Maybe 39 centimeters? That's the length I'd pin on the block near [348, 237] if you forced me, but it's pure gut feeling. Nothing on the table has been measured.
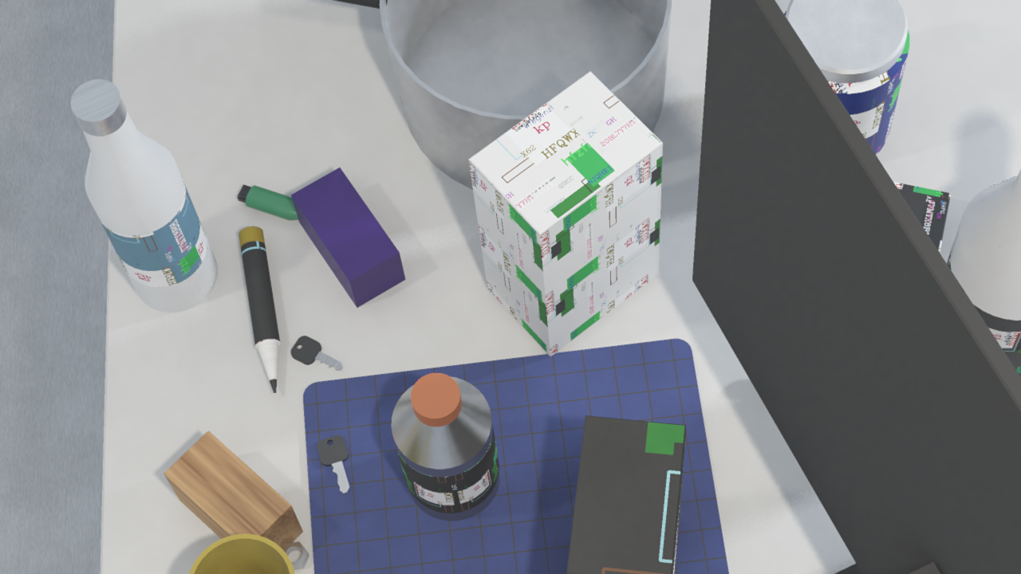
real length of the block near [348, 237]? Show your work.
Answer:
Distance ≈ 134.3 cm
Opposite edges: (312, 182), (385, 291)
Apparent size = sqrt((385 - 312)^2 + (291 - 182)^2) = 131 px
Focal length ≈ 1930 px
True size = distance * apparent size / focal length = 134.3 * 131 / 1930 = 9.1 cm
